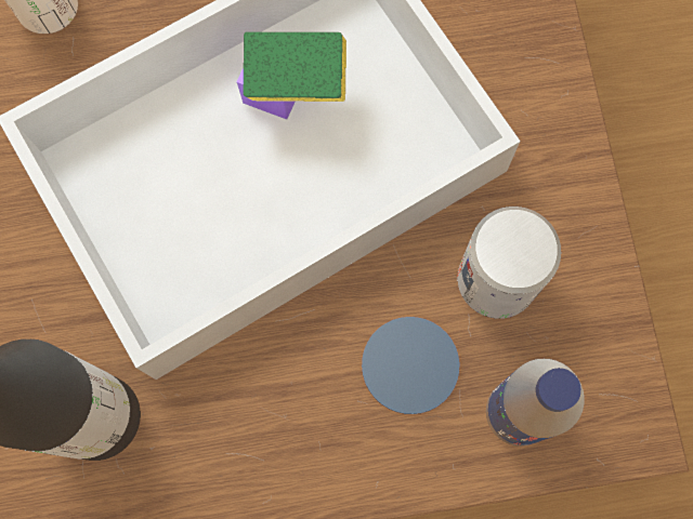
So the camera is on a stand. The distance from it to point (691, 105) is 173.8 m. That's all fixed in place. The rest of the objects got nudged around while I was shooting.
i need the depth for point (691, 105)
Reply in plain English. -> That 173.8 m doesn't fit this picture. I'd estimate 173.8cm.
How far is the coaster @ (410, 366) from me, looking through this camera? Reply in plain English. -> Maybe 82cm.
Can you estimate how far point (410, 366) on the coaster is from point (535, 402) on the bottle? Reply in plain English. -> About 17.5cm, straight-line.
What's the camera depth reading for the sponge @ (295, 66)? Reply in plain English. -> About 80.1cm.
